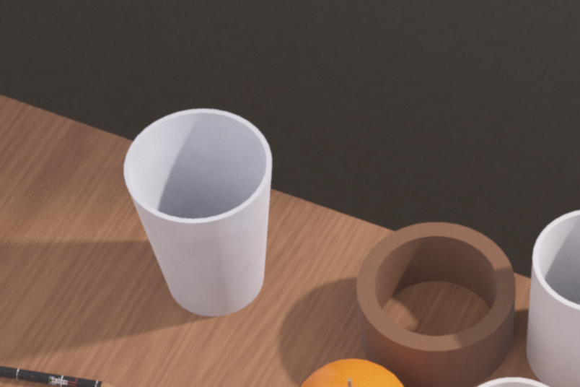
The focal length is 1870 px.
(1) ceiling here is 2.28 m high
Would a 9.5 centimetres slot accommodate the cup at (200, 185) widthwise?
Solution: yes
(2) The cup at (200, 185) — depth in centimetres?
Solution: 118.9 centimetres
